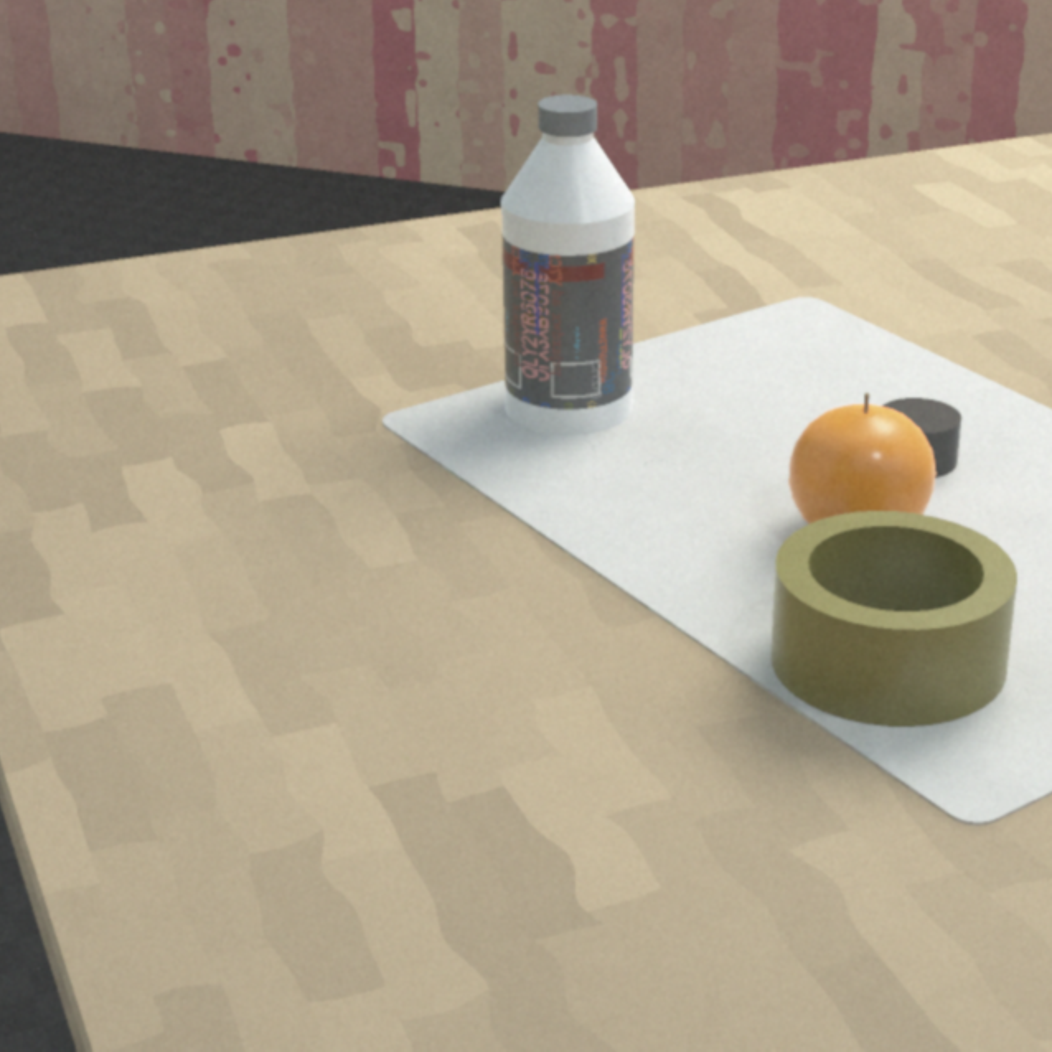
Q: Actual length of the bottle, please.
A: Around 17.8 cm long.
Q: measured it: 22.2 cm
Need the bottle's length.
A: You said it's 22.2 cm.
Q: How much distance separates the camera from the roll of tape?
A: The camera is 109 cm from the roll of tape.
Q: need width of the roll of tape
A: 12.5 cm wide.
